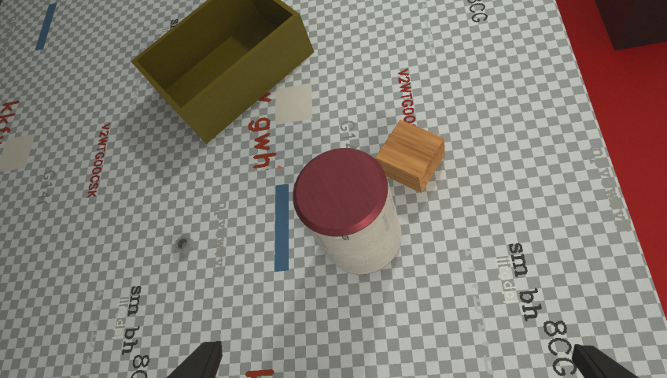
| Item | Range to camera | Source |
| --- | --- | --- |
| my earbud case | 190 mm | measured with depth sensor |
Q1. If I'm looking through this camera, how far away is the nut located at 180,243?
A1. Roughly 496 mm.

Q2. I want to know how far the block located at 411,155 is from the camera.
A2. Roughly 446 mm.

